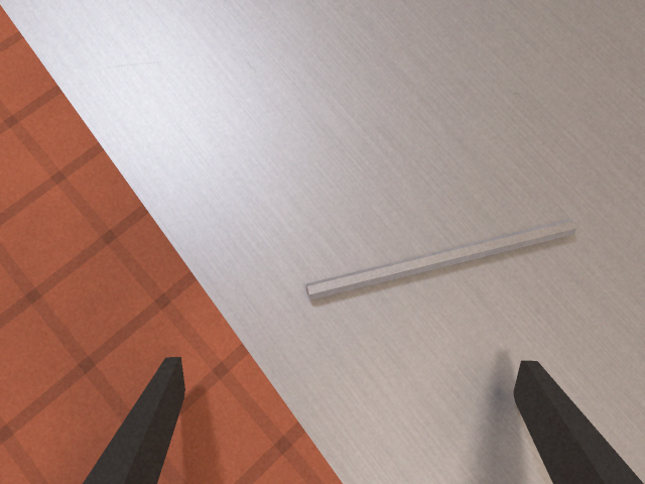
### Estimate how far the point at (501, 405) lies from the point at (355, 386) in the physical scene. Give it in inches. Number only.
1.5

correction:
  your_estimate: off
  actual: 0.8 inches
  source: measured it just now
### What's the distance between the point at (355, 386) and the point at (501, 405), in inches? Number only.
0.8

